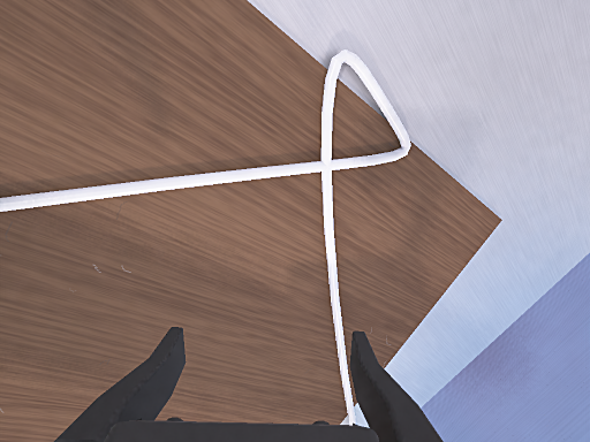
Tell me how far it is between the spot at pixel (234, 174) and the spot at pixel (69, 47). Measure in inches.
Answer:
~3.3 inches
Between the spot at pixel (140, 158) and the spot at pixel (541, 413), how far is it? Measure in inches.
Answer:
~24.9 inches
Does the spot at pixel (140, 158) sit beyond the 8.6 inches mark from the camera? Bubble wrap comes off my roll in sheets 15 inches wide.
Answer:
No
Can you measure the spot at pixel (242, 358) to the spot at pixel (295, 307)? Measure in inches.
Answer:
~1.9 inches
